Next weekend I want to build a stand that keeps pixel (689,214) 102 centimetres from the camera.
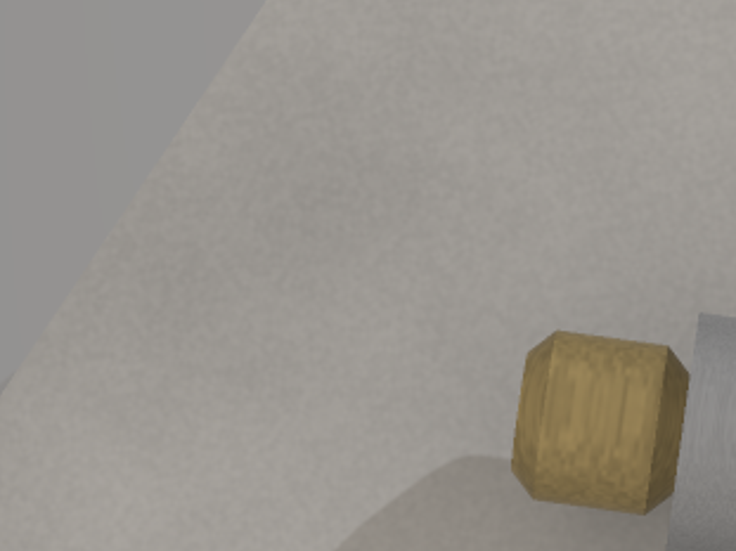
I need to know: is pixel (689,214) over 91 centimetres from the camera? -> nope
